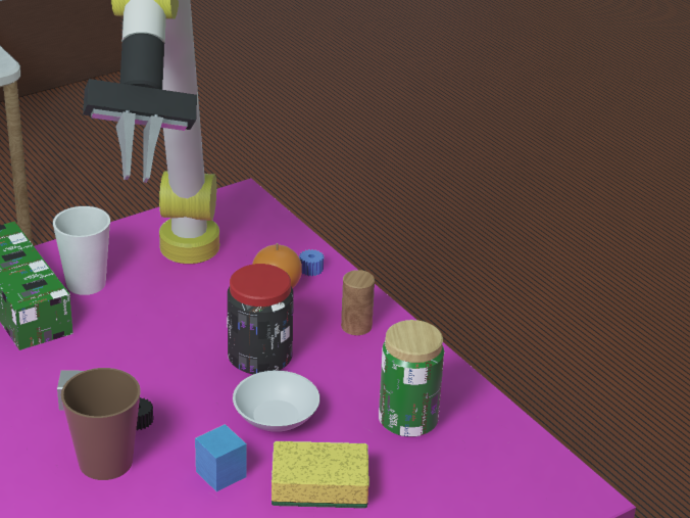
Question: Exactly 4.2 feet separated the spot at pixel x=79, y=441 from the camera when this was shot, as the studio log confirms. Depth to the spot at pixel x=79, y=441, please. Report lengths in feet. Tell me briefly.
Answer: From what you told me, 4.2 feet.

